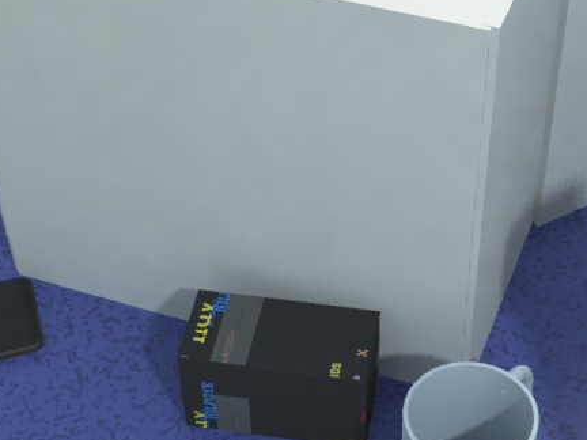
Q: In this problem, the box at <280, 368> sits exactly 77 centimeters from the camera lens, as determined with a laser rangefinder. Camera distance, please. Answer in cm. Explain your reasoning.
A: Depth ≈ 77.0 cm, as given
There's nothing to calculate: the depth is 77.0 cm.
